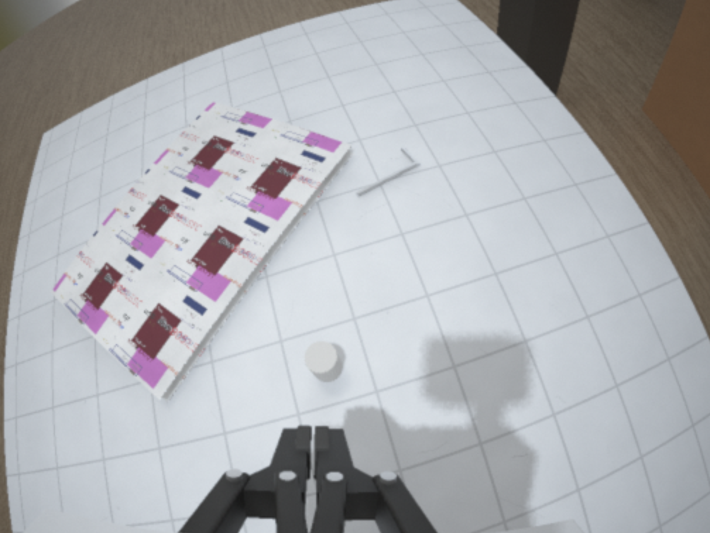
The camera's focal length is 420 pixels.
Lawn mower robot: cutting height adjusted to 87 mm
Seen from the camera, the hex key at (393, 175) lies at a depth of 328 mm.
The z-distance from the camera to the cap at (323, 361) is 241 mm.
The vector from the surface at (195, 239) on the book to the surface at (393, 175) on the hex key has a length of 163 mm.
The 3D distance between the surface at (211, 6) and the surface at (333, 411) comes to 2775 mm.
